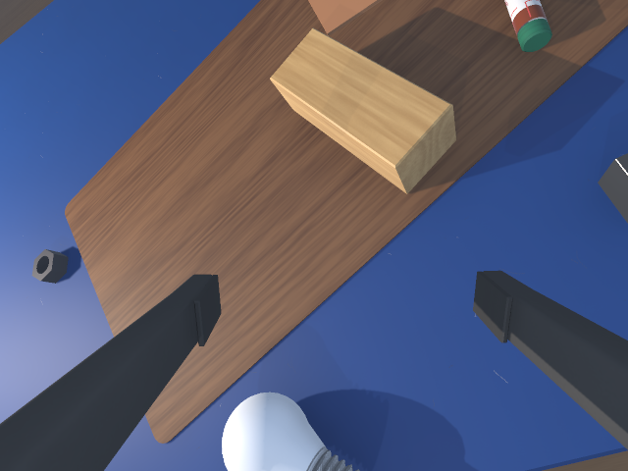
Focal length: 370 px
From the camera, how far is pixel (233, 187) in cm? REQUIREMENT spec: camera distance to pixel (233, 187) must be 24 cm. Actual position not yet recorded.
28.5 cm
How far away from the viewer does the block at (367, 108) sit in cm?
21.2 cm
